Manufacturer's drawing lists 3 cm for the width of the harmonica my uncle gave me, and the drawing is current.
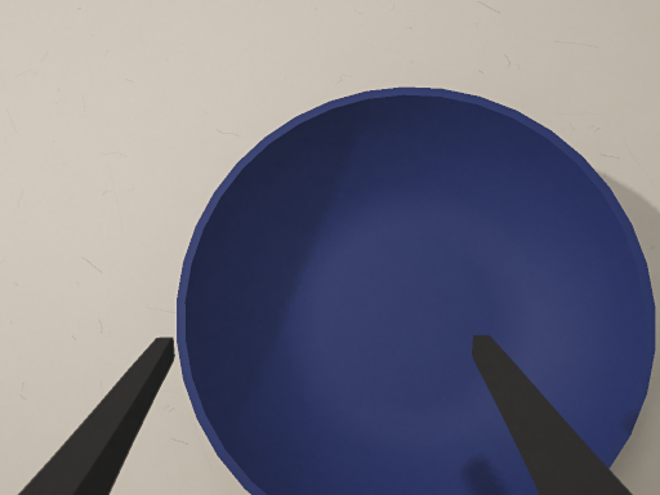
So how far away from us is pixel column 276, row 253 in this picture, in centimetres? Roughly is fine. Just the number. 21
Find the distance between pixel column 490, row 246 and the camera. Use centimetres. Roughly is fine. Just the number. 21
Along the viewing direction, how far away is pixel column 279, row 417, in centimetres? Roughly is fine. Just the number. 19
